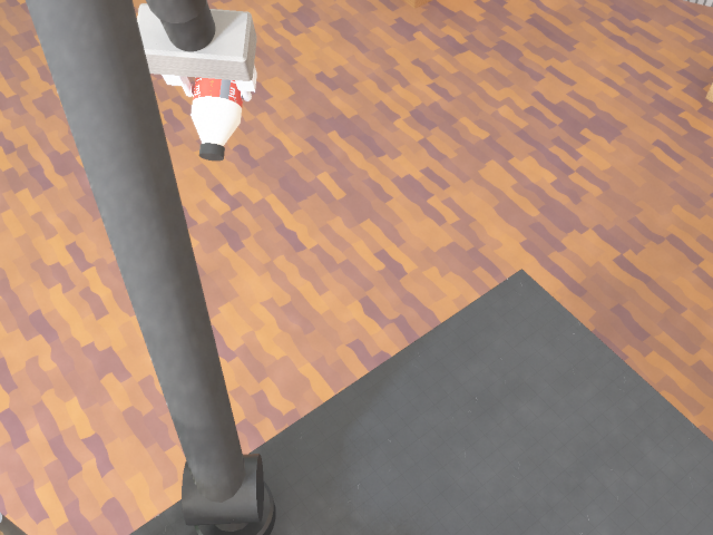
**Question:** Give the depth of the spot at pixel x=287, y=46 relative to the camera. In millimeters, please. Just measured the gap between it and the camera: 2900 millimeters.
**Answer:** 2900

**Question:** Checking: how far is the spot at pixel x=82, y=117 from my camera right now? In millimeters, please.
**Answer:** 448

